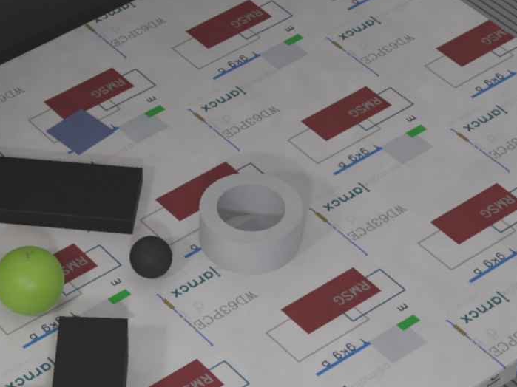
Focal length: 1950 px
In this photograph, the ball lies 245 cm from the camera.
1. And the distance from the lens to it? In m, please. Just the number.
2.45
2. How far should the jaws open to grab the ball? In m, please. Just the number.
0.05
